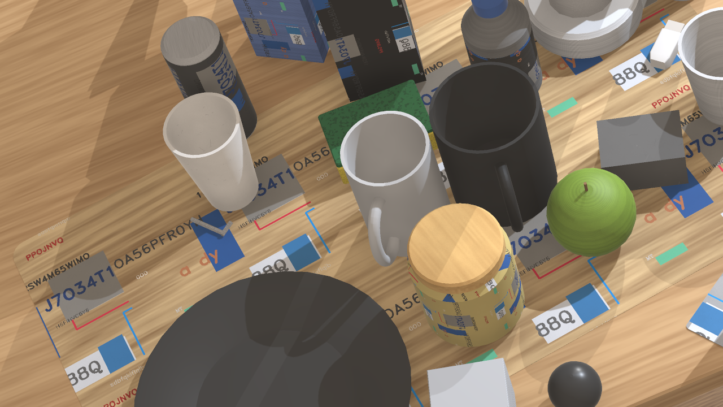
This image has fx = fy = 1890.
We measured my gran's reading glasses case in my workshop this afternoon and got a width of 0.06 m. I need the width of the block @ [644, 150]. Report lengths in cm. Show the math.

Depth ≈ 157.9 cm
Endpoints: (600, 157), (683, 146)
Apparent size = √((683 - 600)² + (157 - 146)²) = 84 px
Real size = depth × apparent size / focal length = 157.9 × 84 / 1890 = 7.0 cm
